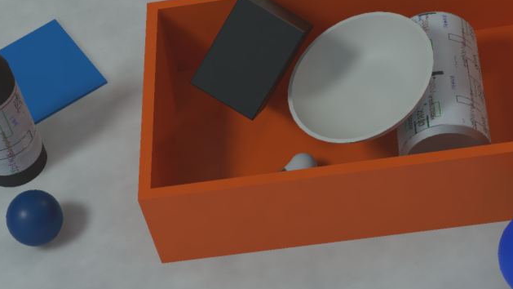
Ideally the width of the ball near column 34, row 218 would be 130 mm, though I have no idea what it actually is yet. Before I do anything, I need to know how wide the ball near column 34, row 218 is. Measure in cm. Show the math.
Distance ≈ 119.9 cm
Edges: (14, 238), (54, 198)
Apparent size = √((54 - 14)² + (238 - 198)²) = 57 px
Focal length ≈ 1610 px
Actual size = distance × apparent size / focal length = 119.9 × 57 / 1610 = 4.2 cm
